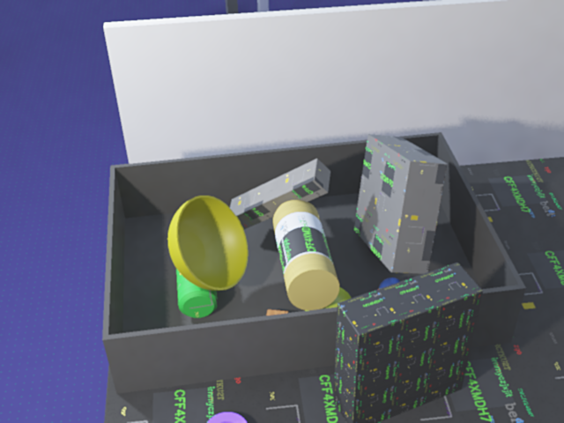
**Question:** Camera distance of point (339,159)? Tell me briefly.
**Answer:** I'd say 138.6 centimetres.

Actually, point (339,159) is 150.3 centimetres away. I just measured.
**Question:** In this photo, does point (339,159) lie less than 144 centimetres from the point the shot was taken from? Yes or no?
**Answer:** no

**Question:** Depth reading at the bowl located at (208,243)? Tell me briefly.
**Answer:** Depth: 133.5 centimetres.

